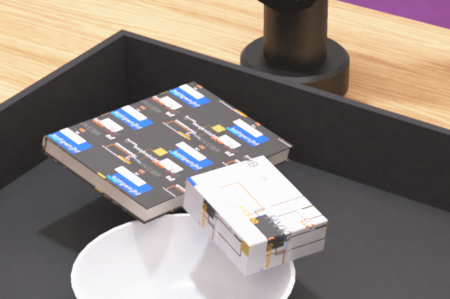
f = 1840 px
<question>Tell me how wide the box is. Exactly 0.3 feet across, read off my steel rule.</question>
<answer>0.3 feet, as you mentioned.</answer>
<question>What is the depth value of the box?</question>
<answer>Depth: 4.3 feet.</answer>
